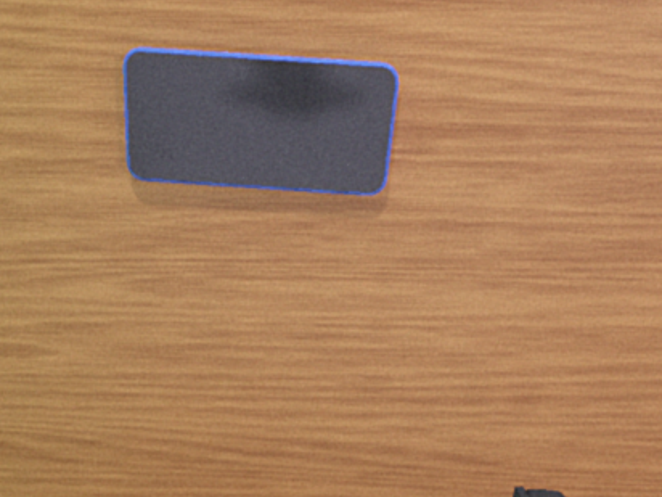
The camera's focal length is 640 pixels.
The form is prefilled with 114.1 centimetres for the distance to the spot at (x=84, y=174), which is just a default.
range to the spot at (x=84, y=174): 37.8 centimetres
